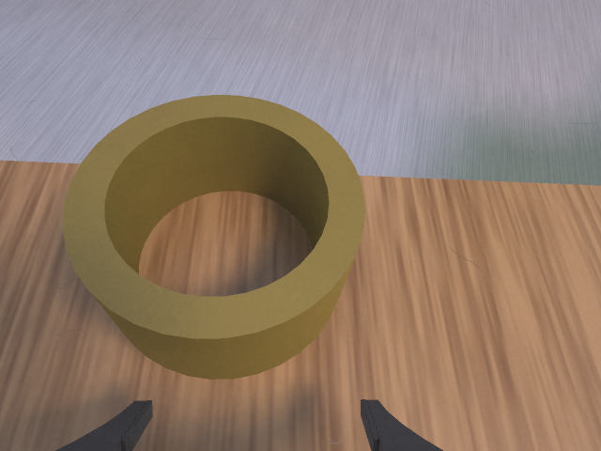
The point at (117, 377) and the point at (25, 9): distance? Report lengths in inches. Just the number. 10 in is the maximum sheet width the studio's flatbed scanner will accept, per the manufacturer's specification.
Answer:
10
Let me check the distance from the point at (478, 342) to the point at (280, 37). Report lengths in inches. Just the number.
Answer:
8.7
